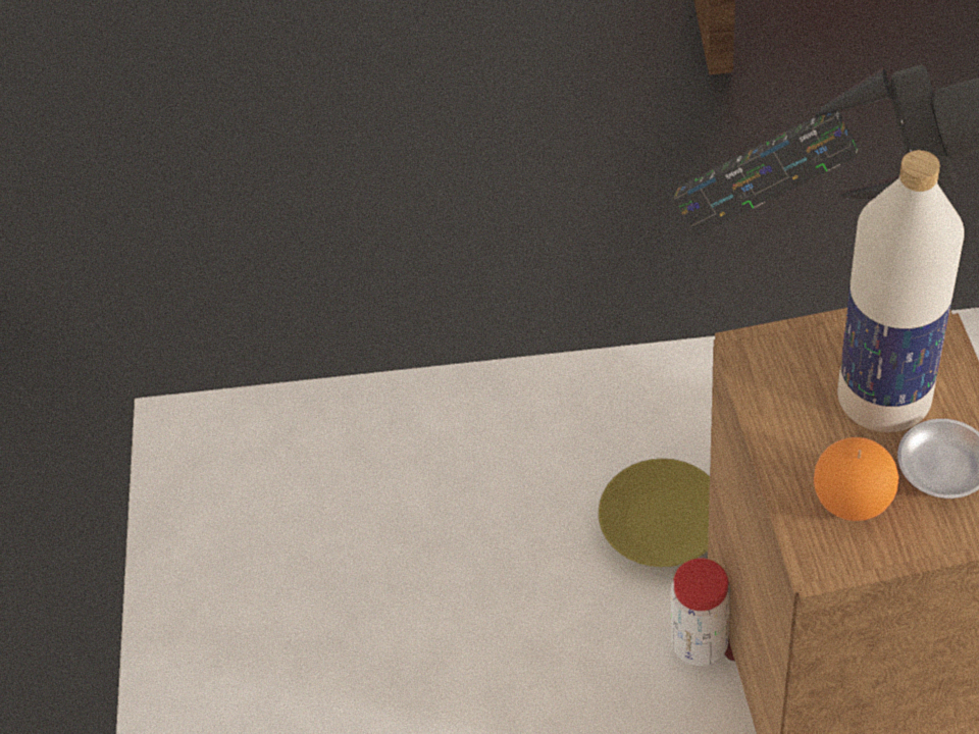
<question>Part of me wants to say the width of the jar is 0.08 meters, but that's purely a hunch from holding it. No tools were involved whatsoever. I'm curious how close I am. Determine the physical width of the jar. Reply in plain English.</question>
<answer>The jar has a width of 0.06 meters.</answer>
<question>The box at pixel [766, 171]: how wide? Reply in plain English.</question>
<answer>In reality, the box at pixel [766, 171] is 0.06 meters wide.</answer>
